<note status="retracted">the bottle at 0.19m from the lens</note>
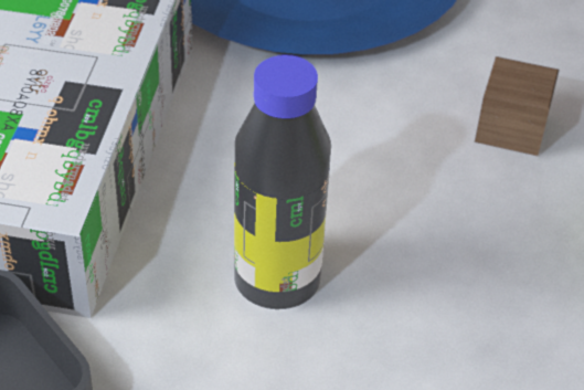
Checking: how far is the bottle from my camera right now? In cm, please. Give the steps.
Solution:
Actual size ≈ 4.7 cm
Edge pixels: (234, 182), (328, 182)
Apparent size = 328 - 234 = 94 px
Focal length ≈ 1260 px
Depth = focal length * actual size / apparent size = 1260 * 4.7 / 94 = 63.0 cm
